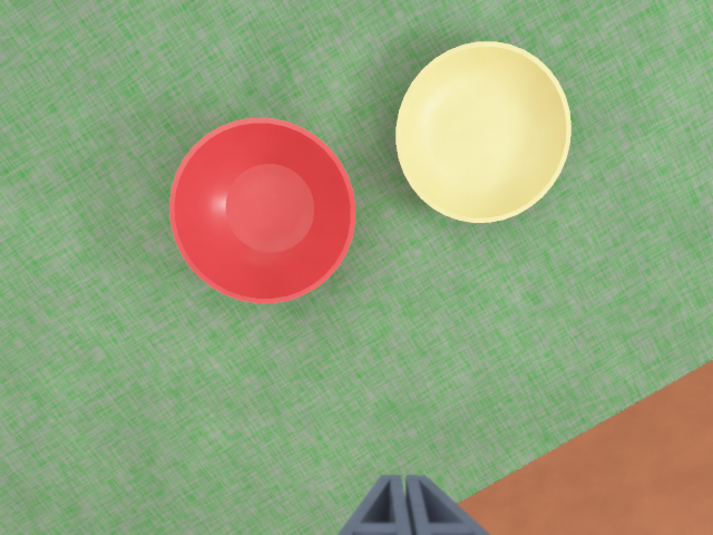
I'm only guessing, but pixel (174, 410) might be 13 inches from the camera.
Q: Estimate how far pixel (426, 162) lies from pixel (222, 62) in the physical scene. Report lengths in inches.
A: 5.8
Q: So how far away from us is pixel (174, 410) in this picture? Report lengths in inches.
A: 15.8
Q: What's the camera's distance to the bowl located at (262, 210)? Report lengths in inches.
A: 14.7
